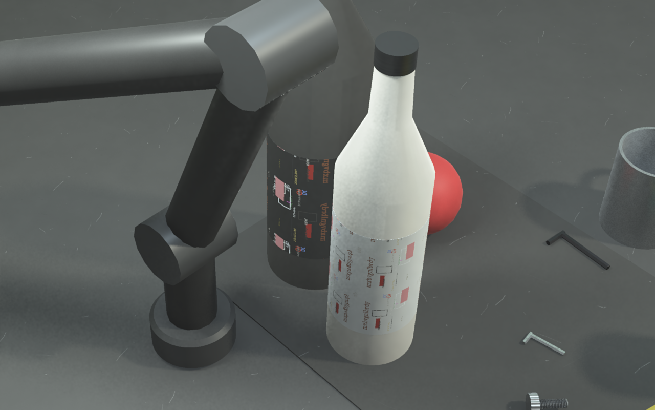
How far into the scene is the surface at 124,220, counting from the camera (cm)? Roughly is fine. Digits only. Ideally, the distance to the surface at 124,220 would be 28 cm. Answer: 103
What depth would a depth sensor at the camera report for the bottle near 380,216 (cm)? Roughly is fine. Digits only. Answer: 79
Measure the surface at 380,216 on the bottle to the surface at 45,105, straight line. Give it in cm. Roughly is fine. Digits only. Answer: 51
